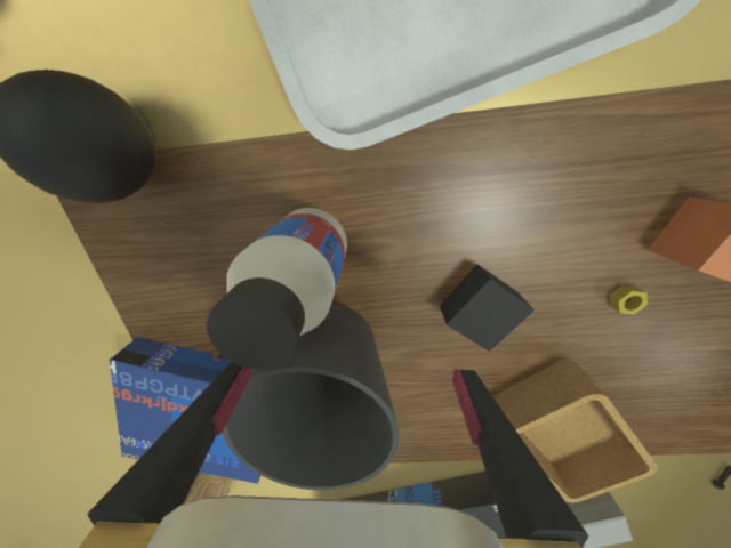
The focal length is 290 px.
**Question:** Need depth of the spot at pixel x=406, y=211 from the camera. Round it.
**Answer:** 17 cm

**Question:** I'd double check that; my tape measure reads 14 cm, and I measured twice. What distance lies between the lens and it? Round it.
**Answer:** 14 cm

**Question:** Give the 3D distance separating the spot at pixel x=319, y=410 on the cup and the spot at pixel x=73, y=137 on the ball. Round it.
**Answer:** 15 cm

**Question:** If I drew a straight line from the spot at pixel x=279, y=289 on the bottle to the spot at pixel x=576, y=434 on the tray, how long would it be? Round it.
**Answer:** 22 cm

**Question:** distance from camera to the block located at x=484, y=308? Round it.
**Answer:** 14 cm

